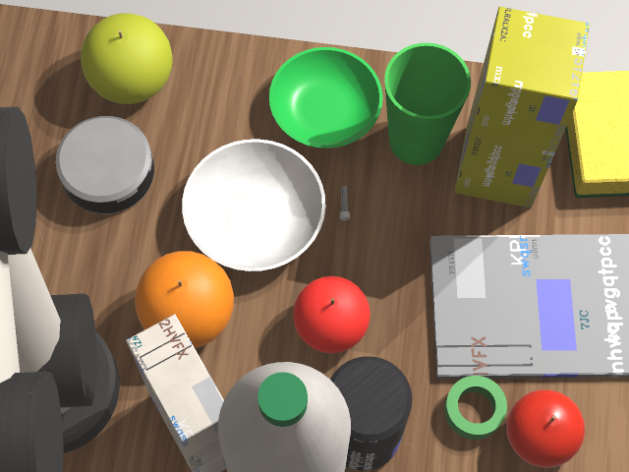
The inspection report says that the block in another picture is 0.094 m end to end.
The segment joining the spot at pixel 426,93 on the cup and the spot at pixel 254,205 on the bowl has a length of 0.185 m.
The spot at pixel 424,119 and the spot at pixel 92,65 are 0.303 m apart.
